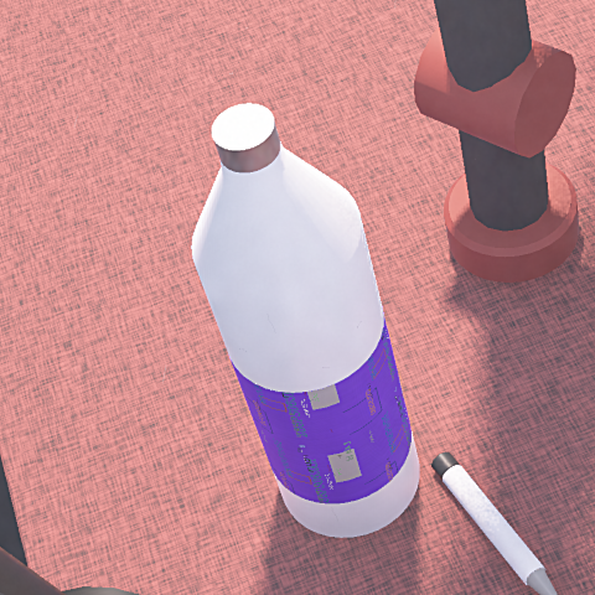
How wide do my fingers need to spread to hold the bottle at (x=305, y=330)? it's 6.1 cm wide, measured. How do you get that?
True size ≈ 6.1 cm (as stated)
There's nothing to calculate: the width is 6.1 cm.
